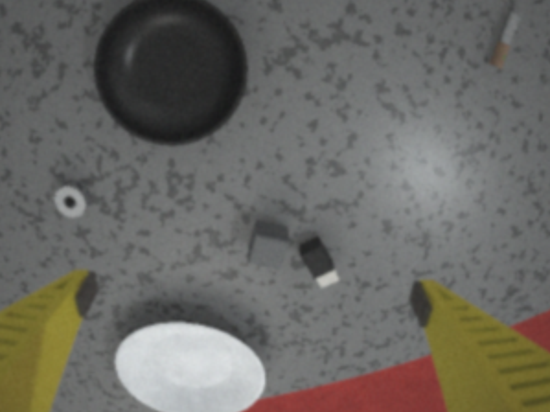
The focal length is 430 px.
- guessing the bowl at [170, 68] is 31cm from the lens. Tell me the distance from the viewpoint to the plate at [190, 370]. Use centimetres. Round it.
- 41cm
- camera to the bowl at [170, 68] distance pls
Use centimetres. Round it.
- 27cm
